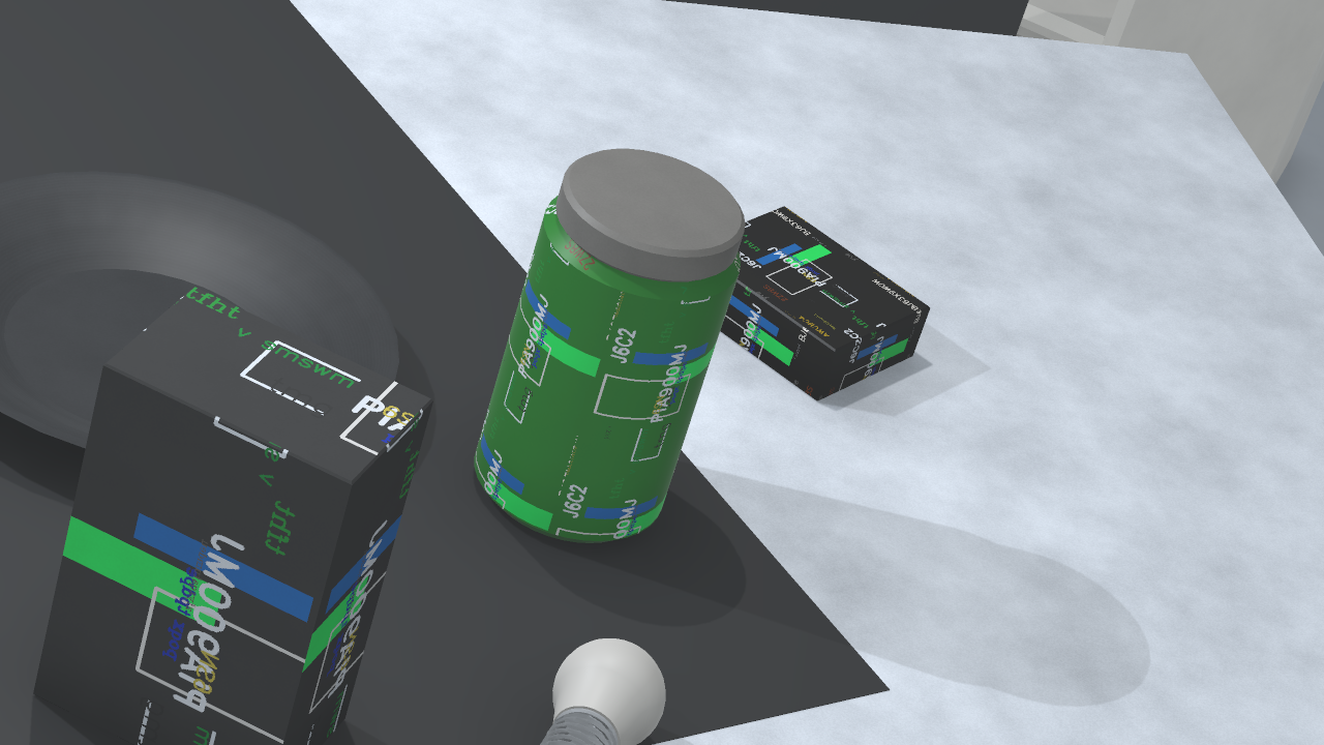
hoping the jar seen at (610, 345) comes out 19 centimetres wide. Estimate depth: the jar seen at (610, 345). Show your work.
Physical size ≈ 7.8 cm
Endpoints: (515, 318), (705, 374)
Size in the image = √((705 − 515)² + (374 − 318)²) = 198 px
Focal length ≈ 3610 px
Depth = focal length × physical size ÷ size in the image = 3610 × 7.8 ÷ 198 = 142.2 cm
